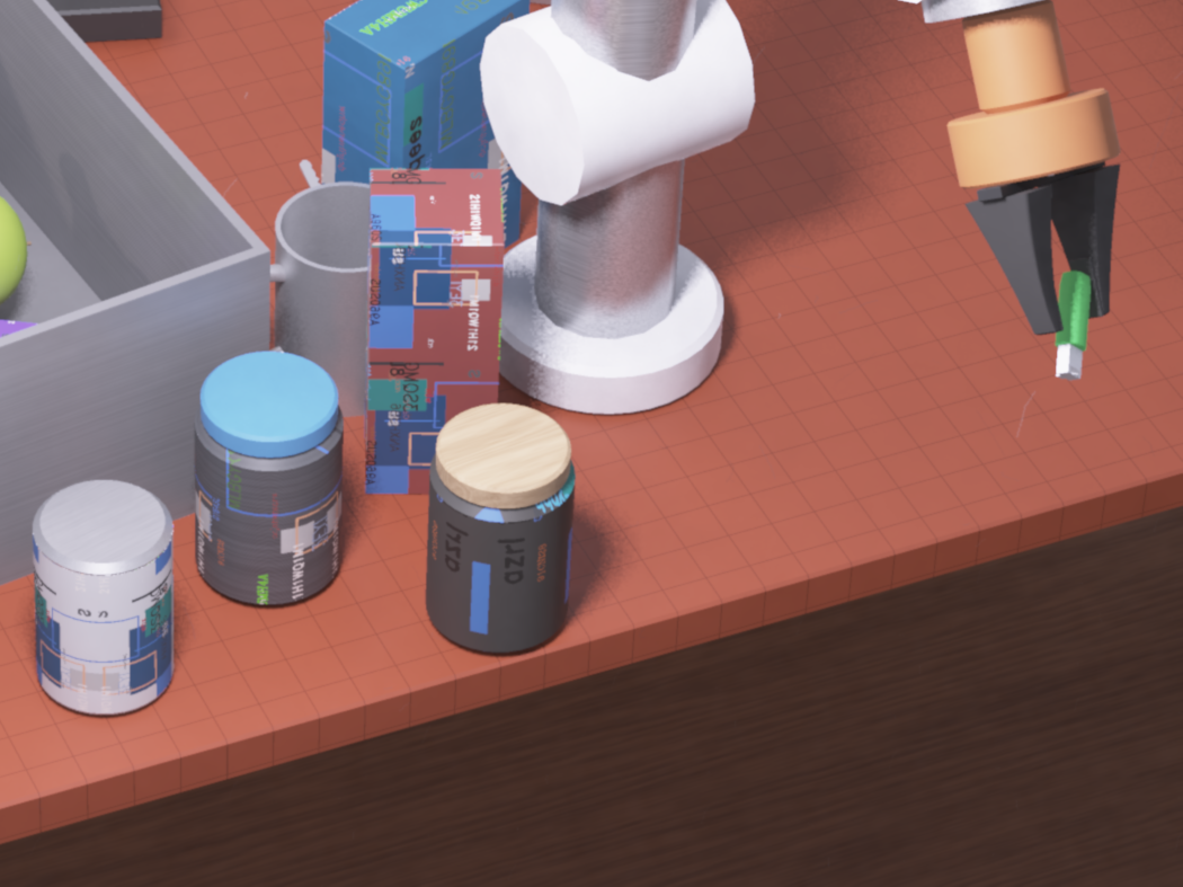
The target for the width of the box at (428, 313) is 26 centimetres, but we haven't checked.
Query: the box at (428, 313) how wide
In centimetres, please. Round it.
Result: Maybe 7 centimetres.
